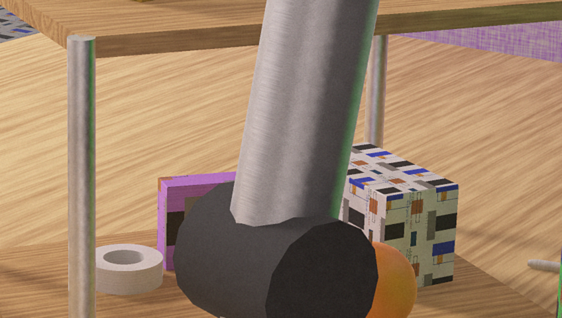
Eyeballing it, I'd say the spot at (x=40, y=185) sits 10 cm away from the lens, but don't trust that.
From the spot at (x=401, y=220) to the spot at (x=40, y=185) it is 42 cm.
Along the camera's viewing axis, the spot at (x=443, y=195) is 128 cm out.
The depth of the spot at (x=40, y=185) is 155 cm.
